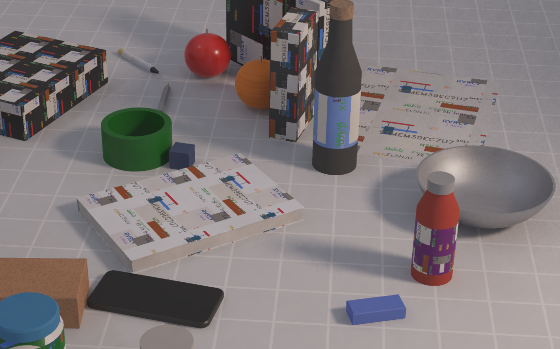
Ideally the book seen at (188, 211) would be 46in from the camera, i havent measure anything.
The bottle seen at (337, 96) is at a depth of 56.9in.
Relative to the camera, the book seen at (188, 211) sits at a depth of 54.4in.
